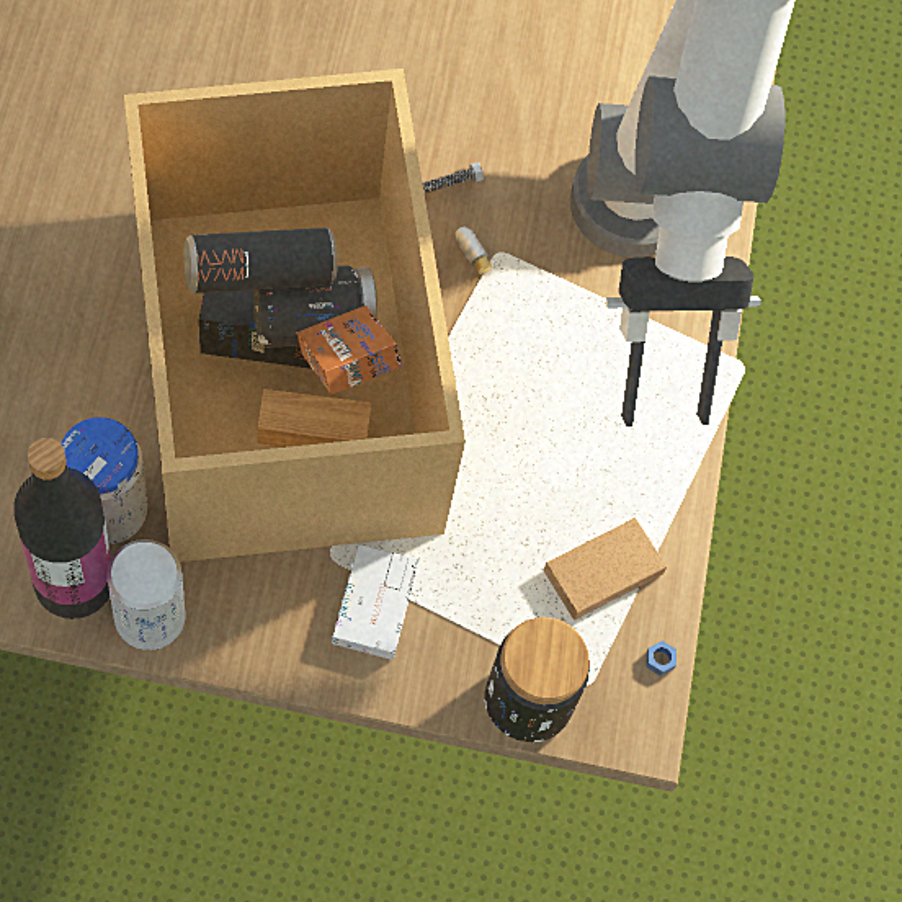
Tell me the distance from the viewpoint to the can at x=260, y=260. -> 1.92 m
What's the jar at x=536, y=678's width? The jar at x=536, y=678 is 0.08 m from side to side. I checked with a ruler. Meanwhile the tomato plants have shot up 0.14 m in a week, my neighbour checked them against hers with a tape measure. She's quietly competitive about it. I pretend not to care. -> 0.08 m
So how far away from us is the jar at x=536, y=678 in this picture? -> 1.89 m
